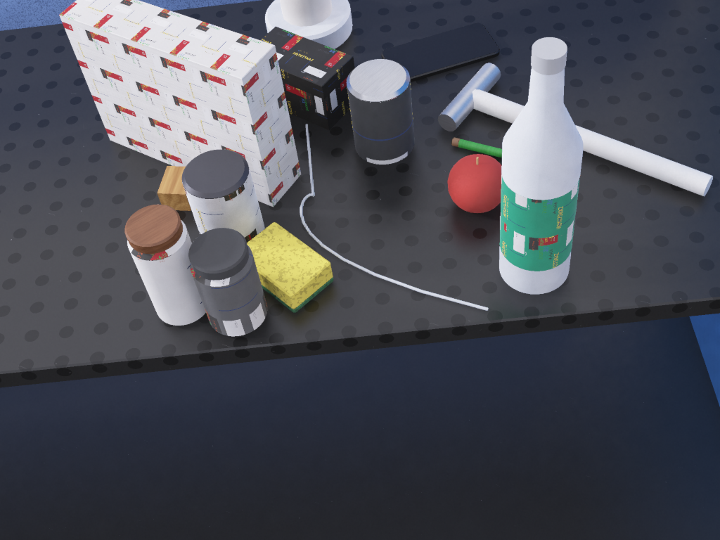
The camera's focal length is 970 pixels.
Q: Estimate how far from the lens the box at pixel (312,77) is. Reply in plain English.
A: About 118.9 cm from the camera.
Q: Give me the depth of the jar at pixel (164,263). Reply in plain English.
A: Around 97.4 cm.
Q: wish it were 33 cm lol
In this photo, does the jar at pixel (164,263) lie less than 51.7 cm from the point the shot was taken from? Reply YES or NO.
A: NO.
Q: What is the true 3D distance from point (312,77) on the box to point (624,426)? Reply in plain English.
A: The distance is about 87.1 cm.
